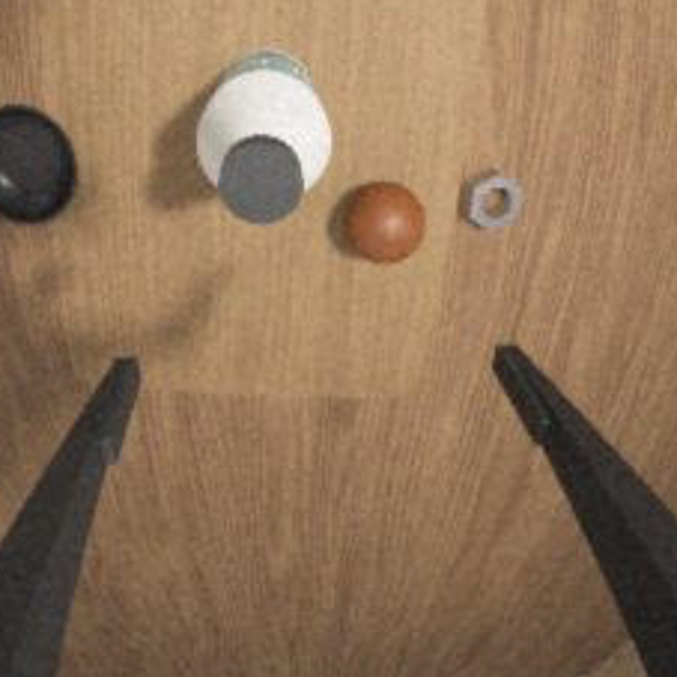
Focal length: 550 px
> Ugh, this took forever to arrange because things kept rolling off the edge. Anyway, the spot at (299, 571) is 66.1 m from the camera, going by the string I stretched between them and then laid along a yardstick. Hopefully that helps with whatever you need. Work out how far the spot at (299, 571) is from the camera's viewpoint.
66.1 m can't be right. It looks like about 66.1 cm.
